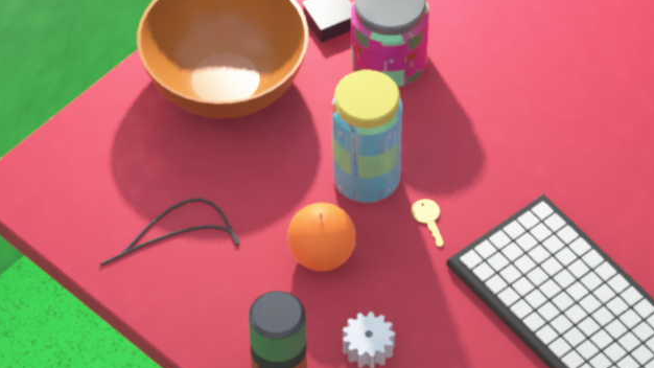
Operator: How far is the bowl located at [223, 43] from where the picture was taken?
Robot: Approximately 2.7 m.
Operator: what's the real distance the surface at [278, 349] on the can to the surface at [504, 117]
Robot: ~0.4 m
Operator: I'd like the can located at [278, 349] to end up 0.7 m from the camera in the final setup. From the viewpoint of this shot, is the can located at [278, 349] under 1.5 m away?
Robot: No.
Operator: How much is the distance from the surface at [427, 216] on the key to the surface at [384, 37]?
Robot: Estimated: 0.2 m.
